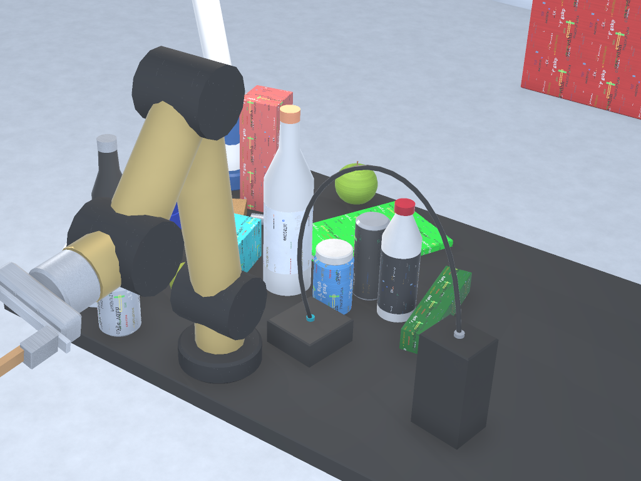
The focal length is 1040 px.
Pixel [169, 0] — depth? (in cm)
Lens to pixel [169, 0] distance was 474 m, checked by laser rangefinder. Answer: About 474 centimetres, going by the photo. Is 474 m a typo?
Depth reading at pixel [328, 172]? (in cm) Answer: 333 centimetres
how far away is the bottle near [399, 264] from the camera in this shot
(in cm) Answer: 153 centimetres
